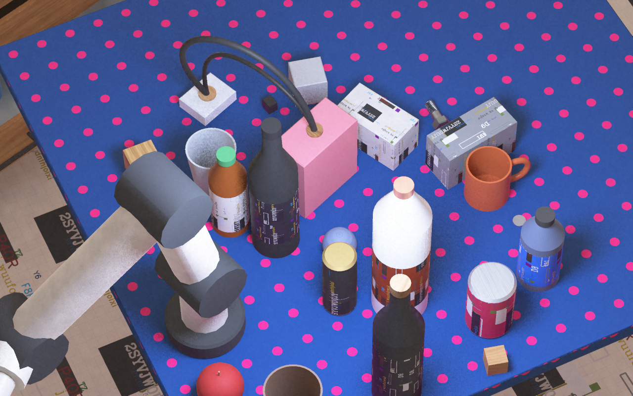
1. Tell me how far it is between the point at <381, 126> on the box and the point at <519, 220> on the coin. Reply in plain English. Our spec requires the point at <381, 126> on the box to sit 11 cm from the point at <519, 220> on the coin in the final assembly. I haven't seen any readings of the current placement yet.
Around 27 cm.
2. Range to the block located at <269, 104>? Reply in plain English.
Its depth is about 375 cm.
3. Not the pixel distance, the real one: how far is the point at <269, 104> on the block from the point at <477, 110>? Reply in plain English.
I'd say 35 cm.
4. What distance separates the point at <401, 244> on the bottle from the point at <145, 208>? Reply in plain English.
The distance is about 41 cm.
